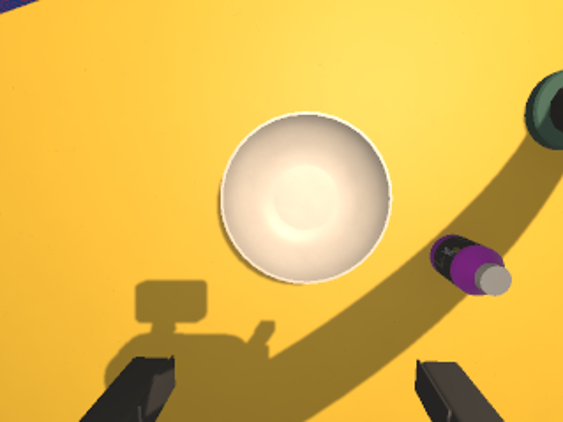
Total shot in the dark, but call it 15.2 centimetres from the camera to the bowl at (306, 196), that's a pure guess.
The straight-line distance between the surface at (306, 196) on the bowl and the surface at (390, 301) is 17 centimetres.
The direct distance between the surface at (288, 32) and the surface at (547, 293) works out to 44.7 centimetres.
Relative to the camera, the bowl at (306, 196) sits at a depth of 46.7 centimetres.
